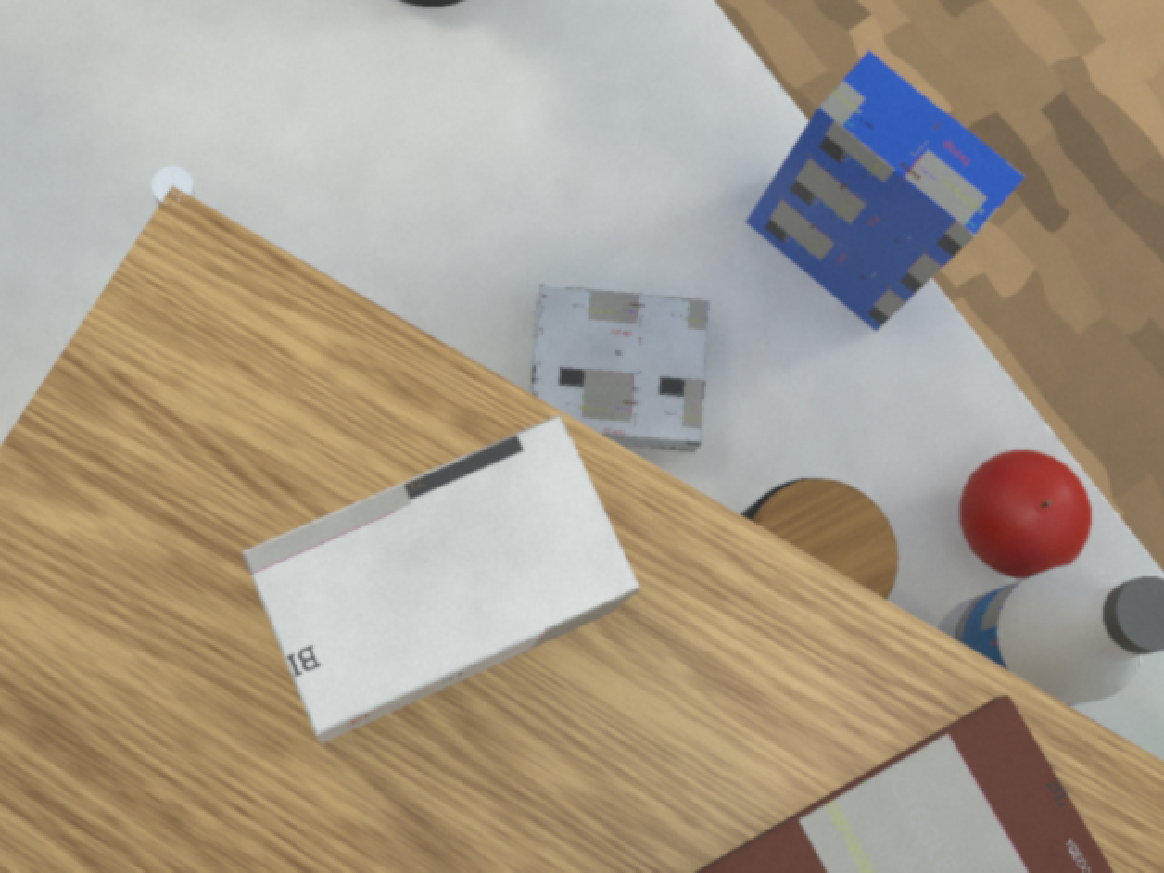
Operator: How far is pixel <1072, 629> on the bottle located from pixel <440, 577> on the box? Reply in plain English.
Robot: In the real scene, pixel <1072, 629> on the bottle and pixel <440, 577> on the box are separated by 14.9 inches, point to point.
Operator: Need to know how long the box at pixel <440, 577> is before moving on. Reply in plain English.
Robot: Along its longest axis, the box at pixel <440, 577> measures 4.3 inches.
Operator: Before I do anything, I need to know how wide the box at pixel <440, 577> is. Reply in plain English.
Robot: Width-wise, the box at pixel <440, 577> comes in at 2.4 inches.
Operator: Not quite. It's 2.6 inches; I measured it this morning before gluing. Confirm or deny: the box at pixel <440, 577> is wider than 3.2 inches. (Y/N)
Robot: N
